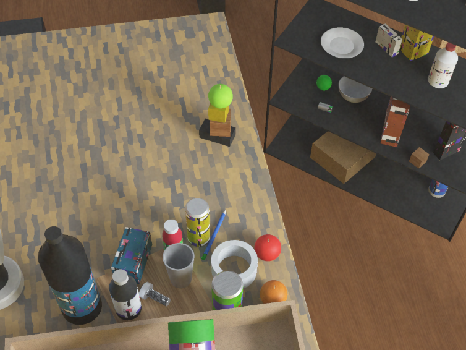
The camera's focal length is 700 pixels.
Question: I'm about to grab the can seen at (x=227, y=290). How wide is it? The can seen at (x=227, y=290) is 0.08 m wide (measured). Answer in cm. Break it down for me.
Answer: Real size ≈ 8.0 cm (as stated)
There's nothing to calculate: the width is 8.0 cm.
